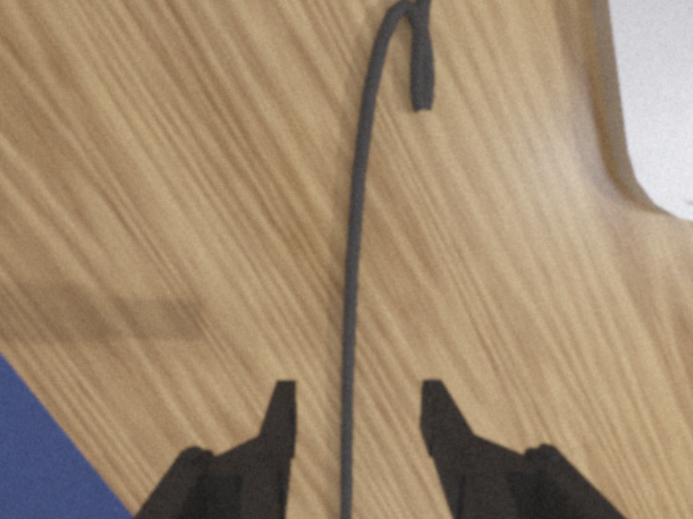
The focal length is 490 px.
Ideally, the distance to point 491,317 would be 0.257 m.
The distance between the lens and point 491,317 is 0.2 m.
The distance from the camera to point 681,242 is 0.195 m.
